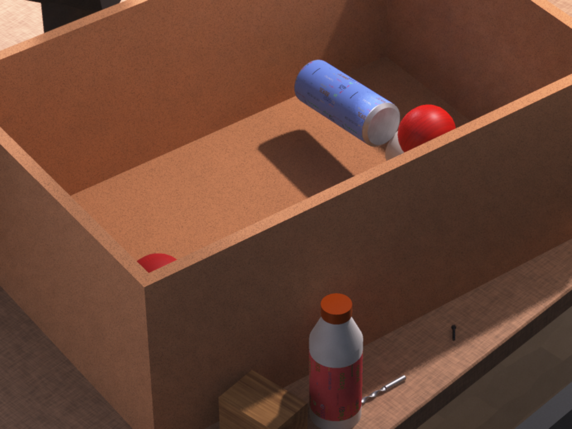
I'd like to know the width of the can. Around 0.05 m.
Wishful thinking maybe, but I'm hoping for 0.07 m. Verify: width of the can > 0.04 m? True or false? True.
